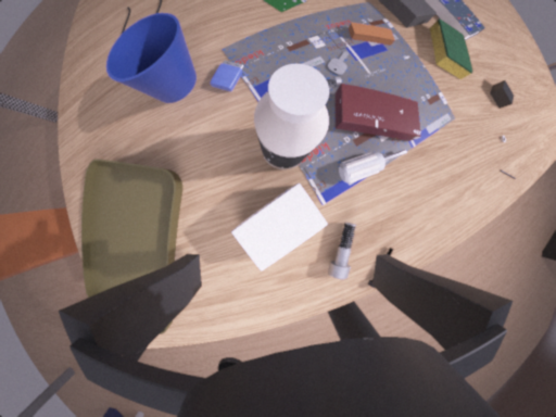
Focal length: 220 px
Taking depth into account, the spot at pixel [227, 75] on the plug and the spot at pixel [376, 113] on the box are 18 centimeters apart.
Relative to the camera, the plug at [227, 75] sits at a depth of 22 centimeters.
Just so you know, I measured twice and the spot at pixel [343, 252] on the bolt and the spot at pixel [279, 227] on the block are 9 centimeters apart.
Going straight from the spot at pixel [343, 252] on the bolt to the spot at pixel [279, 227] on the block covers 9 centimeters.
